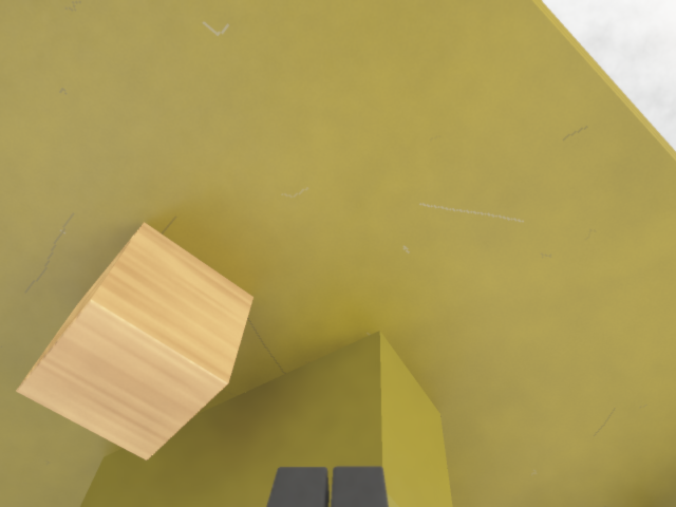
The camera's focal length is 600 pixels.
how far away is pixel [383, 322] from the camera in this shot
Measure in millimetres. 223
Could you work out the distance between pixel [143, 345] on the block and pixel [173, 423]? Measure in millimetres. 31
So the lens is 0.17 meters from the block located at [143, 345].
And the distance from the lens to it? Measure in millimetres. 170
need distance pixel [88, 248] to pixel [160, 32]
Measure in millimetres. 79
